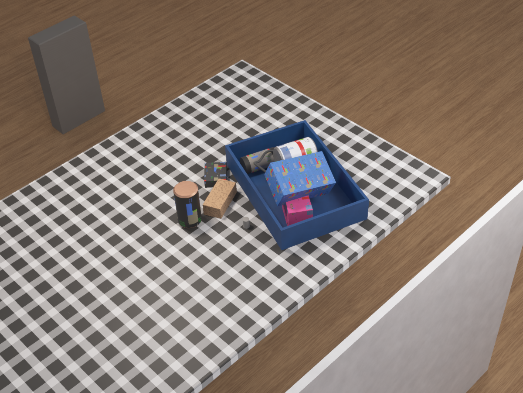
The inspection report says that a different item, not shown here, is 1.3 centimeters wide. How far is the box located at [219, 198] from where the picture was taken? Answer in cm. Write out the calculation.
Actual span ~ 6.2 cm
Edge pixels: (210, 192), (229, 204)
Span in the image = sqrt((229 - 210)**2 + (204 - 192)**2) = 22 px
Focal length ~ 800 px
Depth = focal length * actual span / span in the image = 800 * 6.2 / 22 = 225.5 cm
